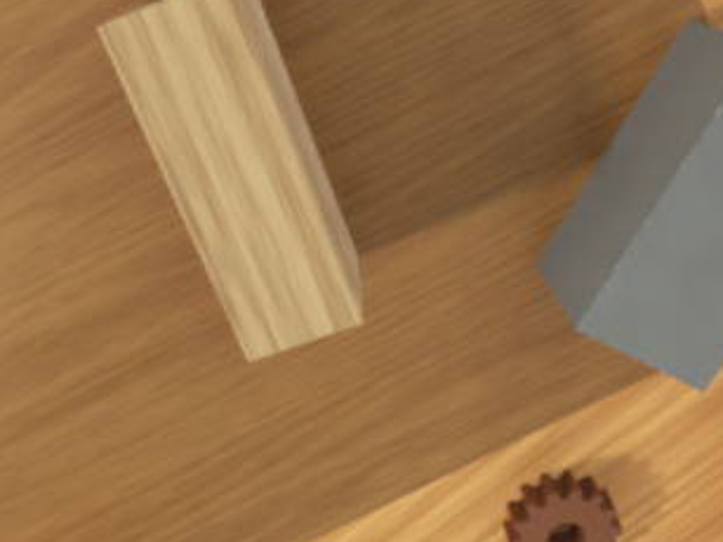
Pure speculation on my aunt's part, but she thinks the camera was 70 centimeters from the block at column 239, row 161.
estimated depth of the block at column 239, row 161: 24.6 centimeters
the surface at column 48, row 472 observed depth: 34.1 centimeters
